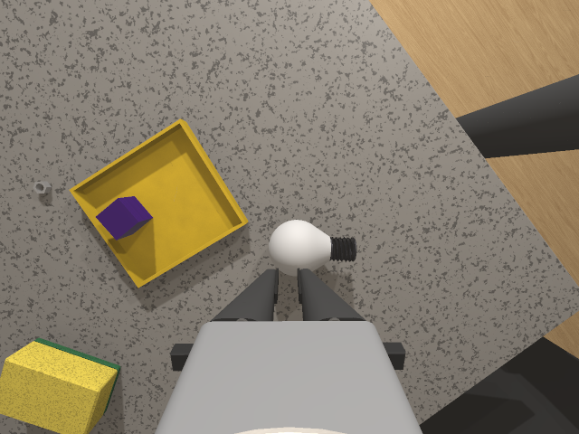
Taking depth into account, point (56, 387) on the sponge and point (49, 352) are 43 millimetres apart.
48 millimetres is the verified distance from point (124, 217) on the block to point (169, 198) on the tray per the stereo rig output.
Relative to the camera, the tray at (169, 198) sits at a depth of 307 millimetres.
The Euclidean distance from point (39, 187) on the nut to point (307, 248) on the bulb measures 298 millimetres.
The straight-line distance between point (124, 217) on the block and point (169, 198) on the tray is 48 millimetres.
